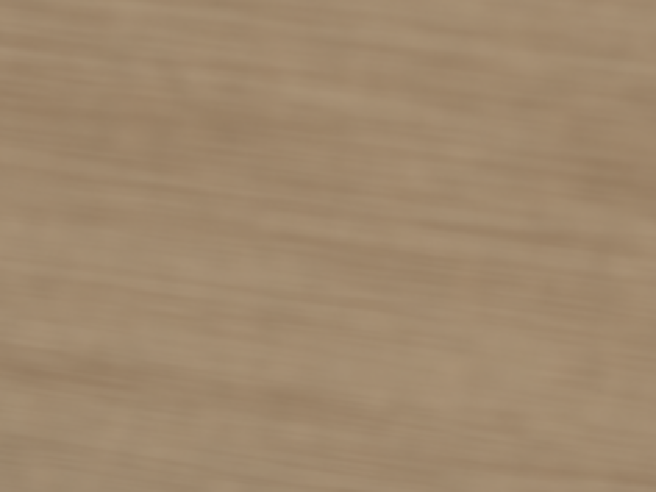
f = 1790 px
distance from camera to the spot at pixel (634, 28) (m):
0.23
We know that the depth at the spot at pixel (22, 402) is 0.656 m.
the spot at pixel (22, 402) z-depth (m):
0.656
